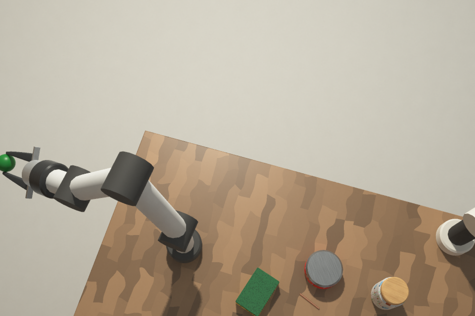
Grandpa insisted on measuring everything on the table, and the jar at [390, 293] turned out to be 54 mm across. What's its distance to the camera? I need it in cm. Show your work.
Actual size: about 5.4 cm (as stated)
Opposite edges: (383, 279), (396, 306)
Size in the image = sqrt((396 - 383)^2 + (306 - 279)^2) = 30 px
Focal length: about 540 px
Depth = focal length * actual size / size in the image = 540 * 5.4 / 30 = 97.2 cm
